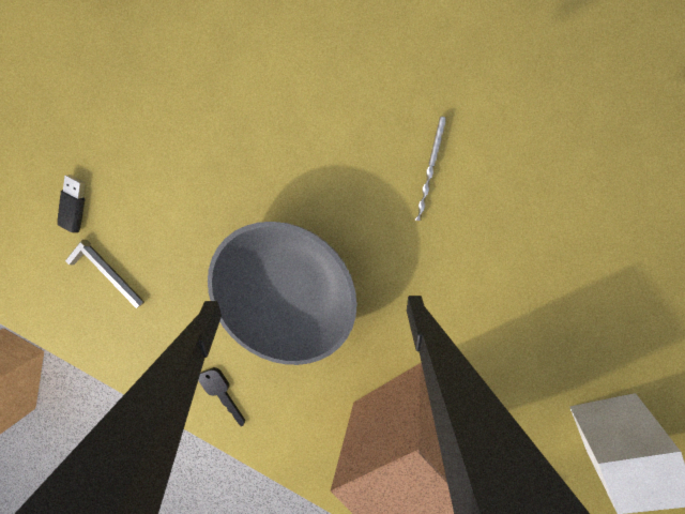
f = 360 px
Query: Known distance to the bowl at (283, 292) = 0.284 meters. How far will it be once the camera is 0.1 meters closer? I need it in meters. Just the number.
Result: 0.184
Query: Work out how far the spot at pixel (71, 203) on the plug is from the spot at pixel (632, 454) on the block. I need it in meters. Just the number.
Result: 0.435
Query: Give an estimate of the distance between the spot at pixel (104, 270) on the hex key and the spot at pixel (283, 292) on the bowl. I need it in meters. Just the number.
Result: 0.162
